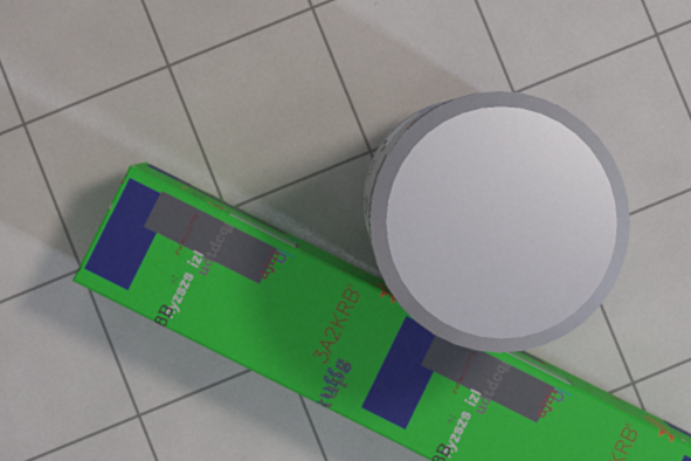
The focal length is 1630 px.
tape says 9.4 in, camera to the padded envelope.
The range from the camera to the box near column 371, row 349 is 19.1 in.
